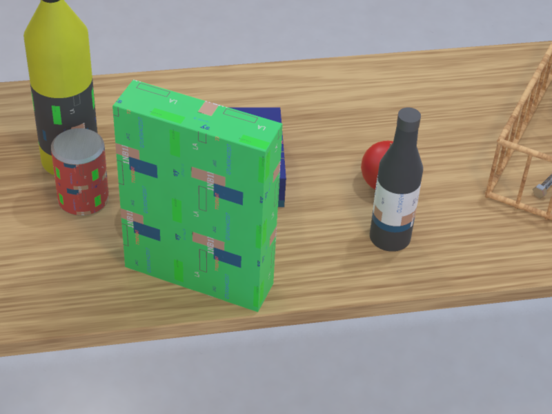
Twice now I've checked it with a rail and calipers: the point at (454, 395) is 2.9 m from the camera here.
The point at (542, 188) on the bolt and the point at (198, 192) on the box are 0.63 m apart.
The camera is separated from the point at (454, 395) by 2.9 m.
